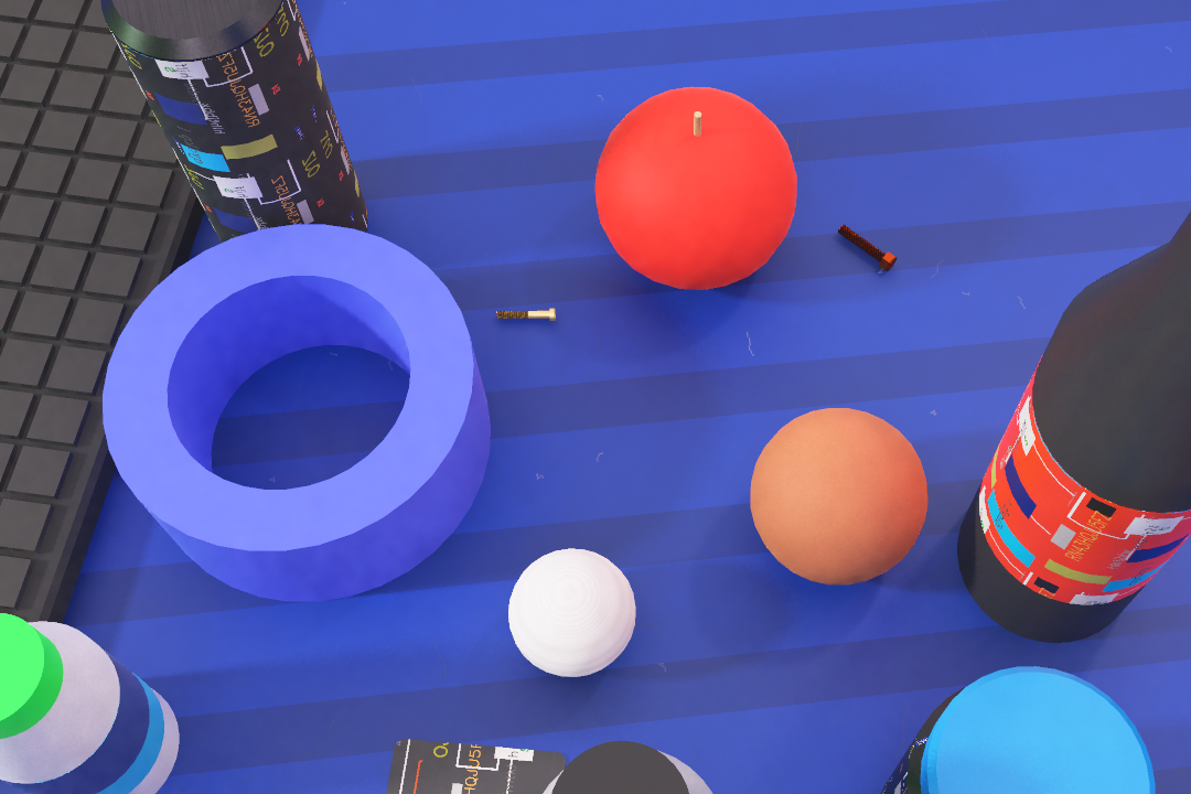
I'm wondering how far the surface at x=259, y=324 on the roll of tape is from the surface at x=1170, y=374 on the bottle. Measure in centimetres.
Roughly 30.5 centimetres
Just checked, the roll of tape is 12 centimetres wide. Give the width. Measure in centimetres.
12 centimetres
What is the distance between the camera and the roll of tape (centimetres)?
Roughly 51.6 centimetres
